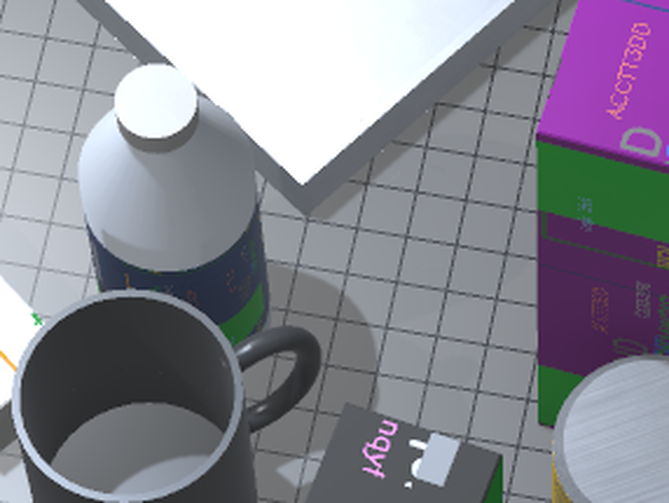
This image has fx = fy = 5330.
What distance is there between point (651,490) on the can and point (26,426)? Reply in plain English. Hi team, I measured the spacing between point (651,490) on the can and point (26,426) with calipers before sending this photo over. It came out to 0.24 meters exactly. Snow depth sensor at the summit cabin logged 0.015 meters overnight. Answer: It's 0.24 meters, as stated.
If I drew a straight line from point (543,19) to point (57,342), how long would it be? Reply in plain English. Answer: I get 0.27 meters.
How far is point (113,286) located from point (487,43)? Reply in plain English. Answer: Straight line: 0.21 meters.
